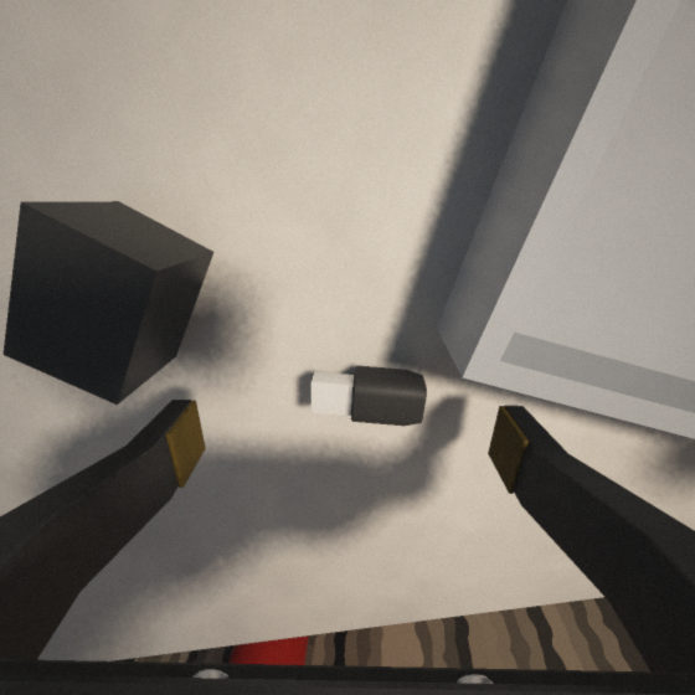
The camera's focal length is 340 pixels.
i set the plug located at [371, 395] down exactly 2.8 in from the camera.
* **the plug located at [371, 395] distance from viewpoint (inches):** 2.8
